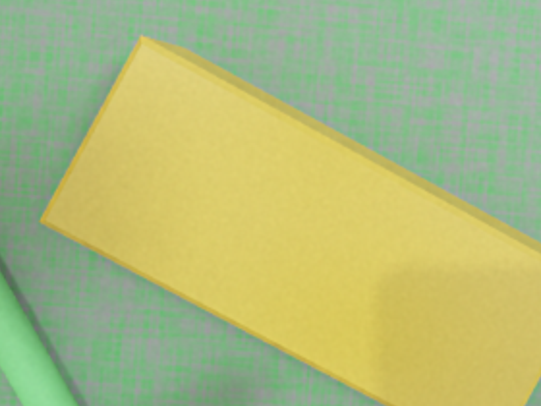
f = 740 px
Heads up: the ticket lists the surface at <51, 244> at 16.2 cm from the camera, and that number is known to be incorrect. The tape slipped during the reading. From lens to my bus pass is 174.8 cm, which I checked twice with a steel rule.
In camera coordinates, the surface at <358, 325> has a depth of 15.2 cm.
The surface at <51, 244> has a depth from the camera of 19.9 cm.
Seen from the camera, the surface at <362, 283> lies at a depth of 15.1 cm.
